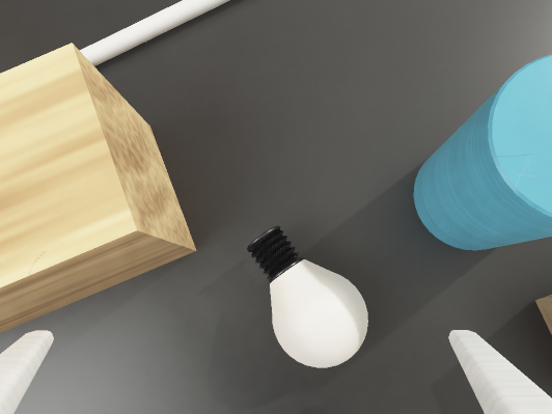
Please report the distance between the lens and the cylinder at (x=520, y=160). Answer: Its depth is about 74 millimeters.
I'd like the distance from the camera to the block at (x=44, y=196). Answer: 82 millimeters, roughly.
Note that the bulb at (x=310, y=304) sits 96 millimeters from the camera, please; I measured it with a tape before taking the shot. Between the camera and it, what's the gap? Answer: Depth: 96 millimeters.
